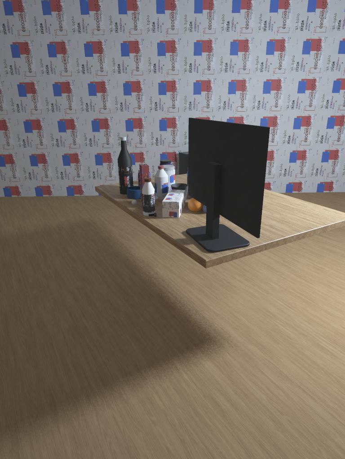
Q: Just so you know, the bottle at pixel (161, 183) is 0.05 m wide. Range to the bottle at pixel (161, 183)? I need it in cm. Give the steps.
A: Actual size = 5.0 cm, as given
Opposite edges: (154, 182), (167, 182)
Size in pixels = 167 − 154 = 13 px
Focal length ≈ 330 px
Distance from the camera = focal length × actual size / size in pixels = 330 × 5.0 / 13 = 126.9 cm
